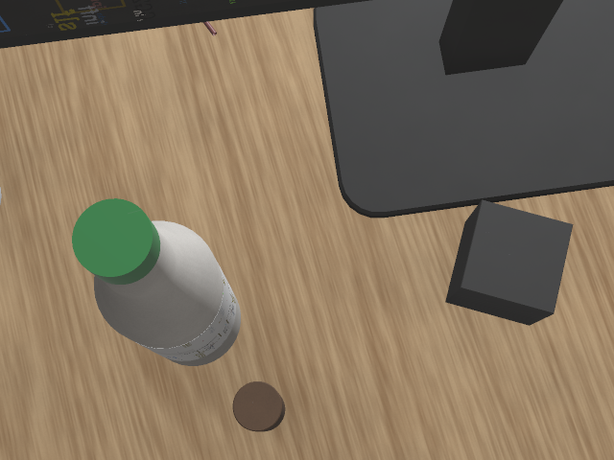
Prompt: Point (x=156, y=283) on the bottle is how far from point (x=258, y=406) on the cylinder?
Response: about 14 cm

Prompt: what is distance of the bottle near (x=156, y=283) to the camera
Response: about 34 cm

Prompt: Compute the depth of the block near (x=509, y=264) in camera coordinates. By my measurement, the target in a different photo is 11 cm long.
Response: about 49 cm

